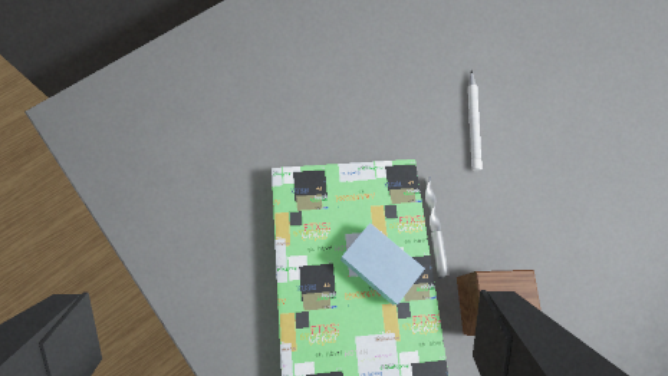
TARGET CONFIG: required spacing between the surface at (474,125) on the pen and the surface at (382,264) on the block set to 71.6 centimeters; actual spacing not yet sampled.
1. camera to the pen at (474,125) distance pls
It's roughly 48.6 centimeters from the lens.
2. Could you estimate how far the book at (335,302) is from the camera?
It's 41.4 centimeters away.
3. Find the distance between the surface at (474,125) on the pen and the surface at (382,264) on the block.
Roughly 19.1 centimeters.
